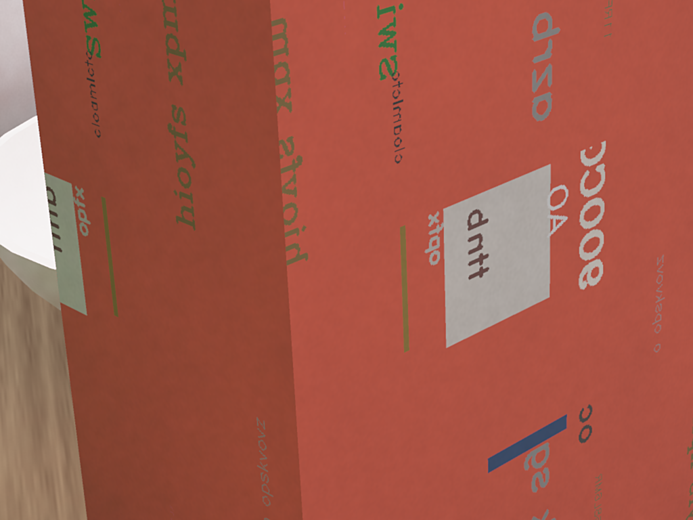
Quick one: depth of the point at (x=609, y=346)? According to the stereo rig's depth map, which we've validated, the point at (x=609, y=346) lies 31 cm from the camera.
31 cm
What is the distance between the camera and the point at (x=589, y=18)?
28 cm
